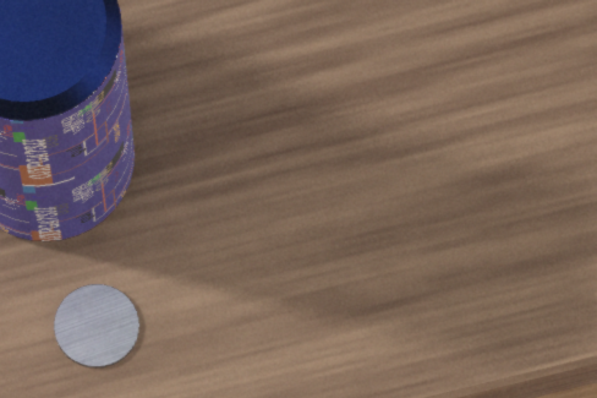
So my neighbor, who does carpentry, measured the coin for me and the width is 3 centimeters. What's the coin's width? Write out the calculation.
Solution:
Physical size ≈ 3.0 cm (from the question)
No estimate is needed, so the answer is 3.0 cm.
